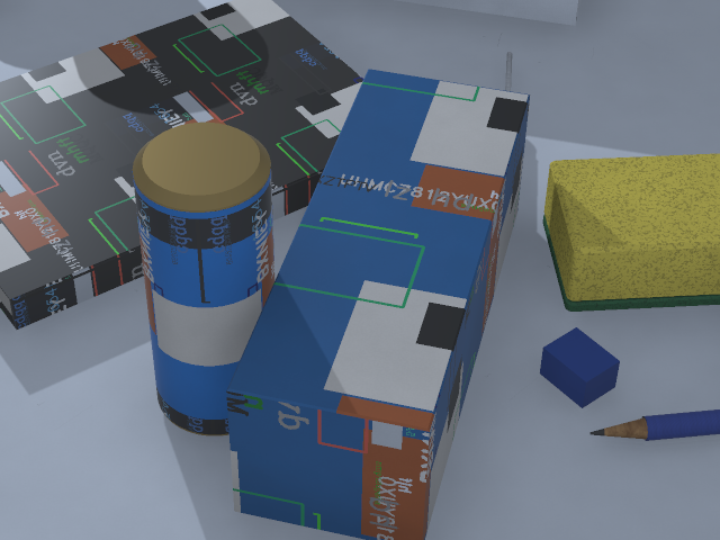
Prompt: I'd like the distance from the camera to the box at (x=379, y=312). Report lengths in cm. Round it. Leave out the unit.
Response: 61

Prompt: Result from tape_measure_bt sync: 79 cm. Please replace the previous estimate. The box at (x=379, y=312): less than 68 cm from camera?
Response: no

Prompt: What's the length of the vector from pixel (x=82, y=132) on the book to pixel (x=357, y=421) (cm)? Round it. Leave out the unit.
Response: 37

